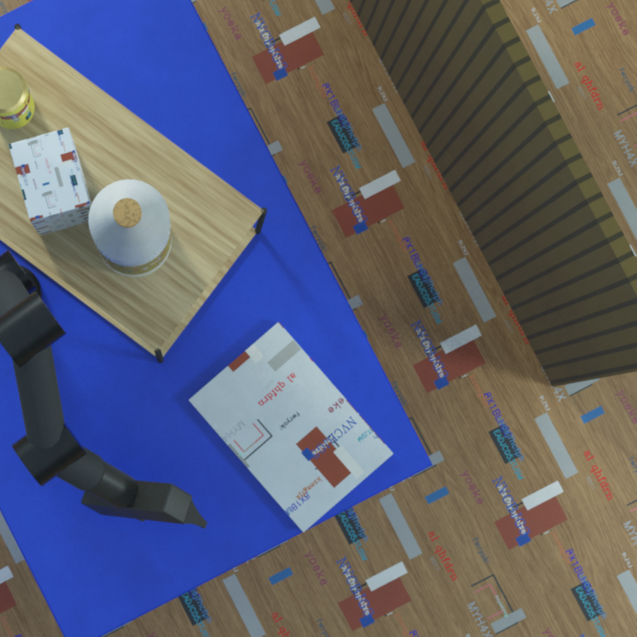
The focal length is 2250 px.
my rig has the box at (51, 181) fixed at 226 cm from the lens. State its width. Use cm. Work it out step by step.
Distance ≈ 226.0 cm (your figure)
Opposite edges: (22, 190), (82, 173)
Size in pixels = √((82 − 22)² + (190 − 173)²) = 62 px
Actual size = distance × size in pixels ÷ focal length = 226.0 × 62 ÷ 2250 = 6.2 cm
